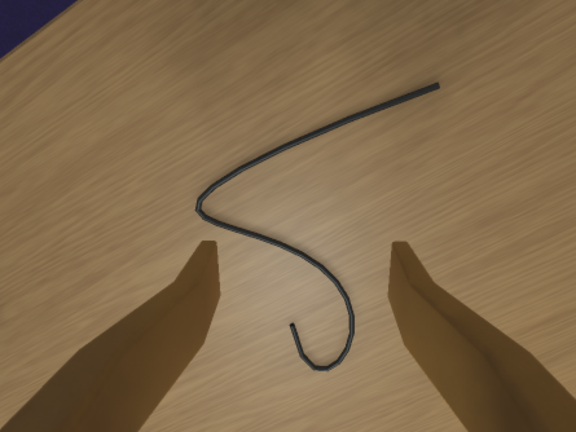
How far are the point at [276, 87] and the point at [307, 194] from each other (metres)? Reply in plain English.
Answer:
My estimate is 0.057m.
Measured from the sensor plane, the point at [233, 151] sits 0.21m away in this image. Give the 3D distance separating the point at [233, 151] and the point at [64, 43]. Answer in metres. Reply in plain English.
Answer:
It comes to 0.092m.
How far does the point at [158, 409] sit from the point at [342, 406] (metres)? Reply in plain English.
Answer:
Straight line: 0.121m.
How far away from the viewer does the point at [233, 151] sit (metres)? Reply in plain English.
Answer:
The answer is 0.21m.
